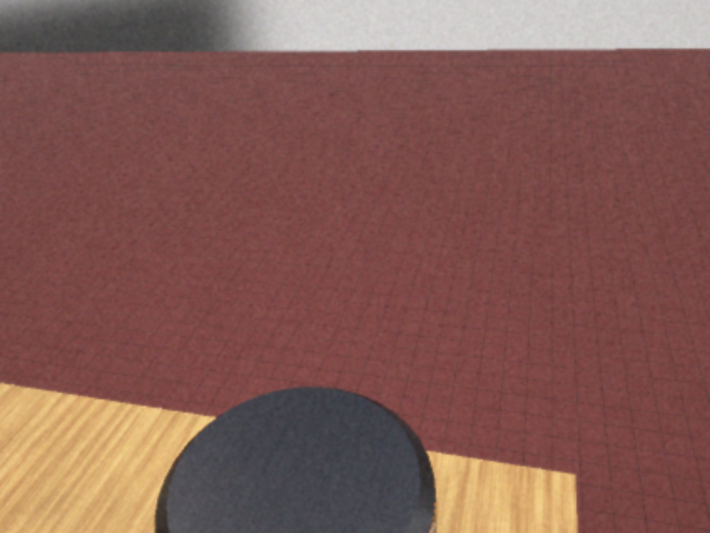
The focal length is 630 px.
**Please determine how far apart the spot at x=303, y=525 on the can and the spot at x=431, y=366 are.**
Roughly 153.8 centimeters in a straight line.

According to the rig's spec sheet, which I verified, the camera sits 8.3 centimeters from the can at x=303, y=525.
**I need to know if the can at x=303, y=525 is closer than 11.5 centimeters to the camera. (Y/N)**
Y

